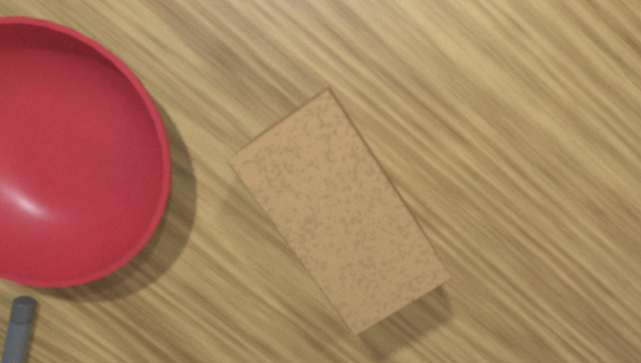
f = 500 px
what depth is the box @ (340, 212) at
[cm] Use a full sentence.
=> Relative to the camera, the box @ (340, 212) sits at a depth of 19.2 cm.
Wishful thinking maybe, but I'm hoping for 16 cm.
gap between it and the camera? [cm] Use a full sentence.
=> The camera is separated from the box @ (340, 212) by 19.2 cm.
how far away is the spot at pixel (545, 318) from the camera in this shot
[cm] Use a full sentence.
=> Relative to the camera, the spot at pixel (545, 318) sits at a depth of 29.7 cm.
